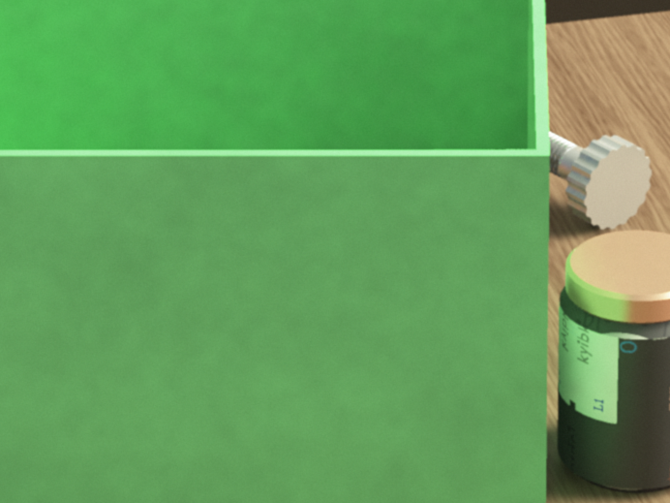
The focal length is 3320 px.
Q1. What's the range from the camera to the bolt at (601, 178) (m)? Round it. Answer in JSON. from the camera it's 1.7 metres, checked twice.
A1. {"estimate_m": 1.7}

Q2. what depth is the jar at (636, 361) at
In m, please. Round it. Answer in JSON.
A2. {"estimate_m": 1.5}

